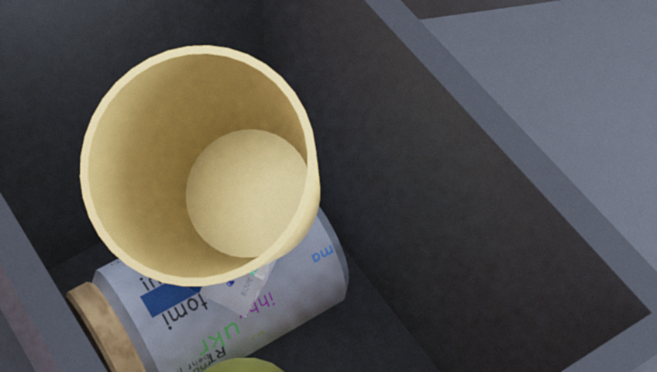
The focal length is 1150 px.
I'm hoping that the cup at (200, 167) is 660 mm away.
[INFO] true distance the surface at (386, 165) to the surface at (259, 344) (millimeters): 120
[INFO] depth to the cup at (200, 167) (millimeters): 515
